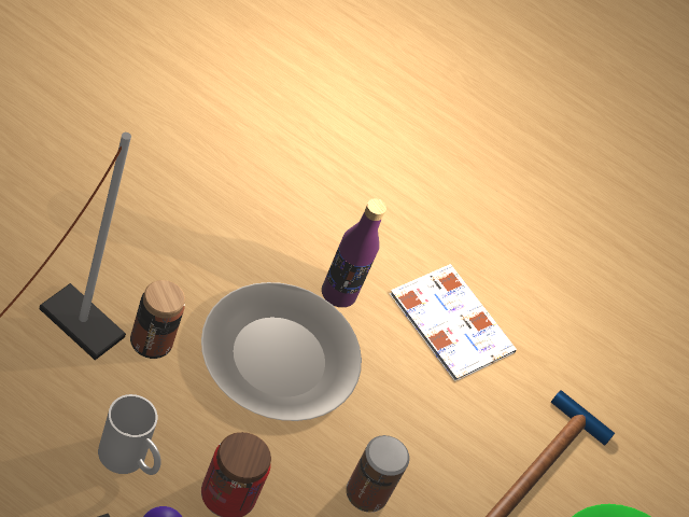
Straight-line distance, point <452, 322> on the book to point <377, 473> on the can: 0.41 metres.
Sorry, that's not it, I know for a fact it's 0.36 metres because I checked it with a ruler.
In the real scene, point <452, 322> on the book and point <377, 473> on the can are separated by 0.36 metres, point to point.
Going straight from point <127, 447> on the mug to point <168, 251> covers 0.37 metres.
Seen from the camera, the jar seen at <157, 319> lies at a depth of 2.22 metres.
